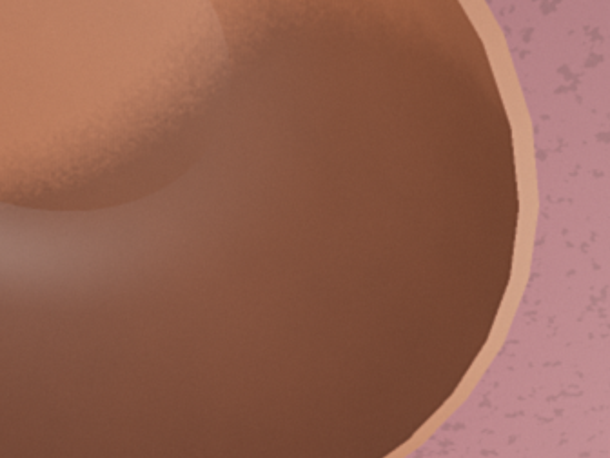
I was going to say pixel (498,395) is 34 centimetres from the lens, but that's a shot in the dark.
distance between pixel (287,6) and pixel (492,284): 6.3 centimetres
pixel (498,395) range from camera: 27.7 centimetres
